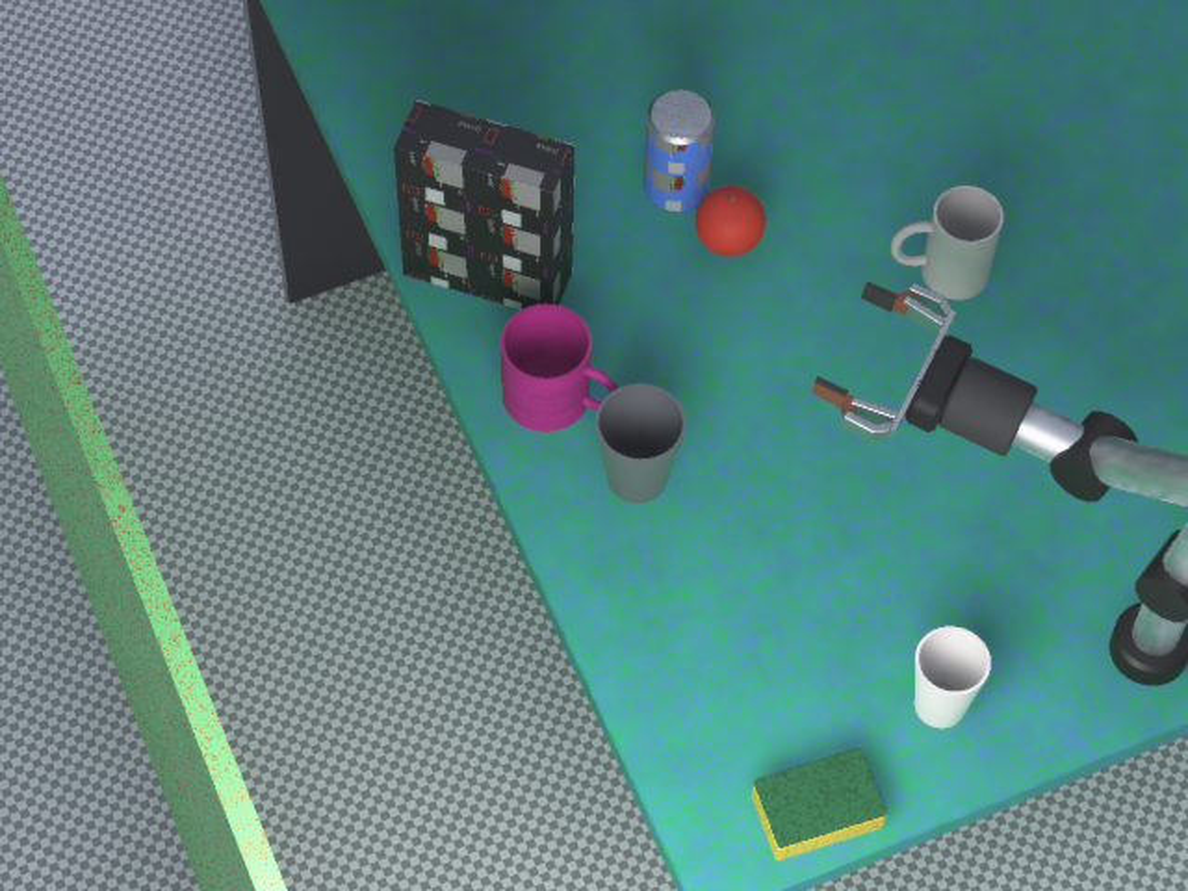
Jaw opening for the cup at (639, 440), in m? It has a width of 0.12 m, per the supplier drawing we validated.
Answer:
0.12 m.
